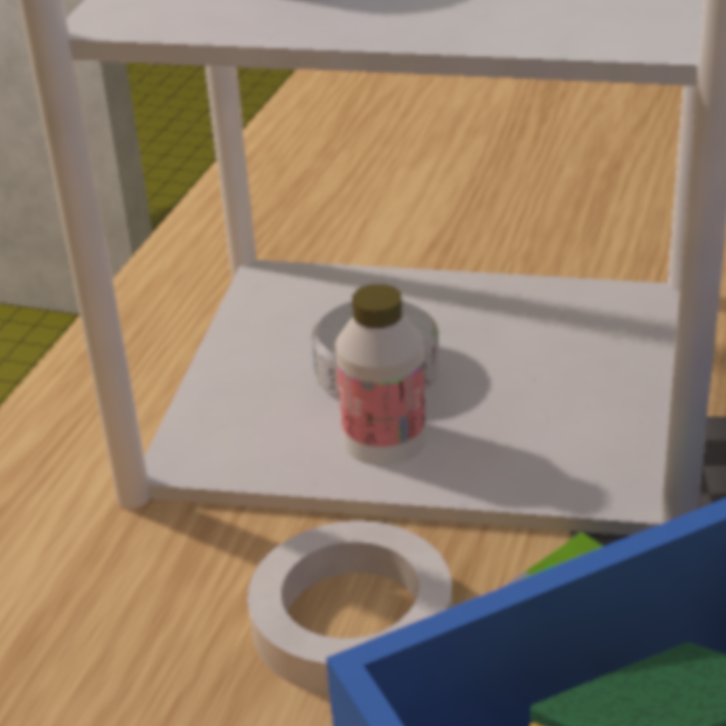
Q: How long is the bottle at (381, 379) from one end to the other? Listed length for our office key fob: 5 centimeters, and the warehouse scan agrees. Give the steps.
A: Depth ~ 88.3 cm
Endpoints: (374, 283), (387, 464)
Apparent span = sqrt((387 - 374)**2 + (464 - 283)**2) = 181 px
Focal length ~ 1450 px
Real span = depth * apparent span / focal length = 88.3 * 181 / 1450 = 11.0 cm
